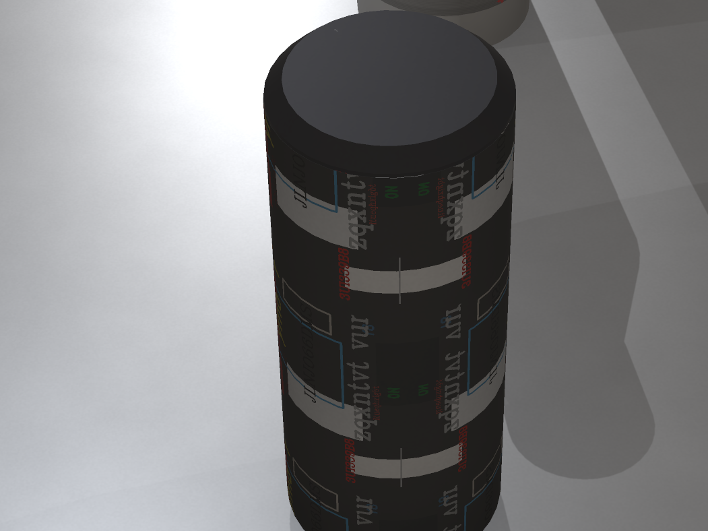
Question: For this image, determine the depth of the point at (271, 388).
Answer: Depth: 58 cm.

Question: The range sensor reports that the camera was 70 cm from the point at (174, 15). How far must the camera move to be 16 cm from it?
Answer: It works out to 54 cm.

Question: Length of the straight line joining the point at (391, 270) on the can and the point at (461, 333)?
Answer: Straight line: 2.9 cm.

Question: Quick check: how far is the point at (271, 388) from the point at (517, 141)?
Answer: Straight line: 12.1 cm.

